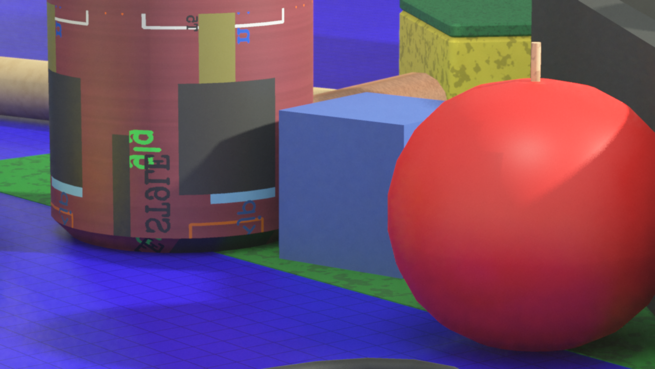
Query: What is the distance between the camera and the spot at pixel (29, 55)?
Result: Around 1193 mm.
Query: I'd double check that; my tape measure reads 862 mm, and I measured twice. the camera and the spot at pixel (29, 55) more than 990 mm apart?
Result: No.
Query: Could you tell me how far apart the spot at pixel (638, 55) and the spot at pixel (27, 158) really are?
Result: Around 222 mm.
